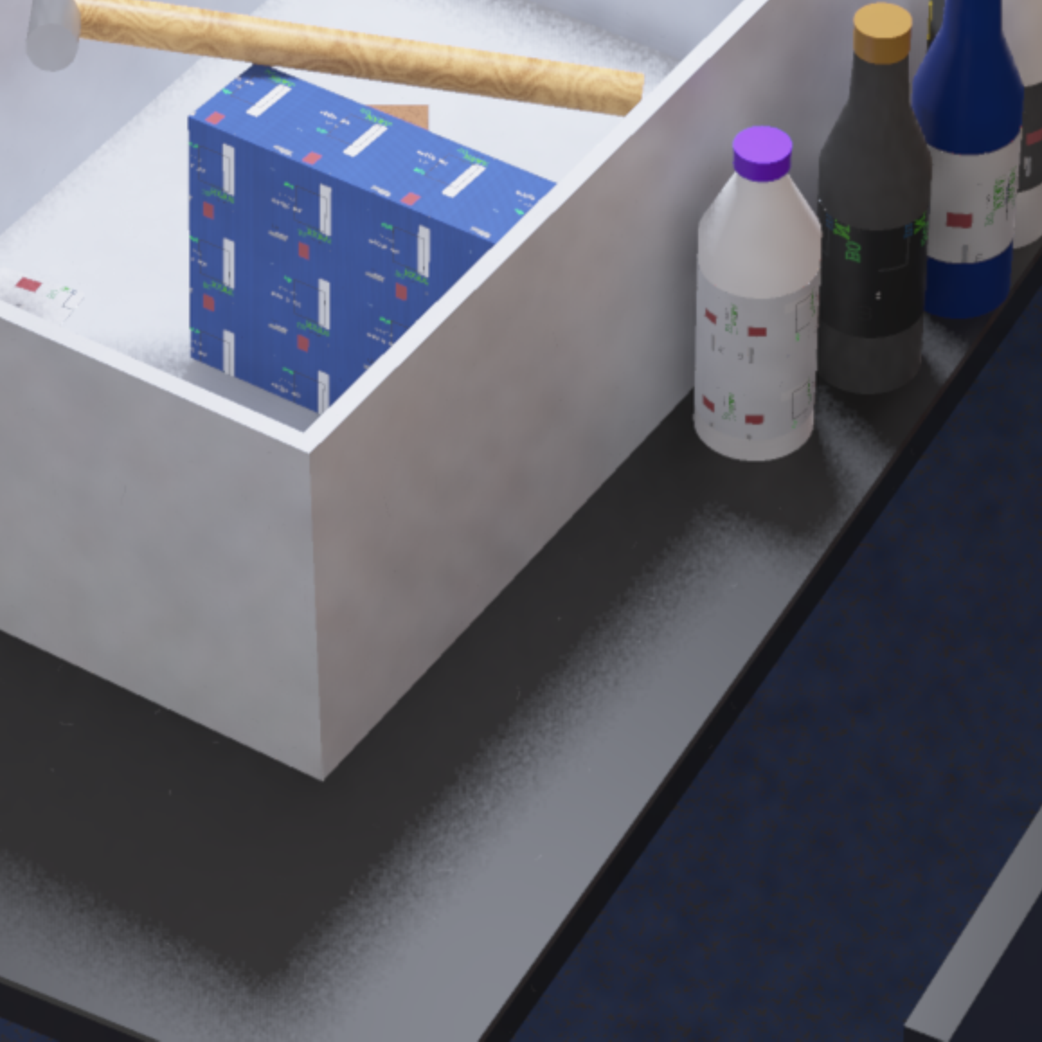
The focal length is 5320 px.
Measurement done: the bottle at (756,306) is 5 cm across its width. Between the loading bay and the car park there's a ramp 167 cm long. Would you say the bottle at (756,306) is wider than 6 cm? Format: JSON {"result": false}
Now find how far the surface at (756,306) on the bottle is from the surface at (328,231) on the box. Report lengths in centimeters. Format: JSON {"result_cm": 18}
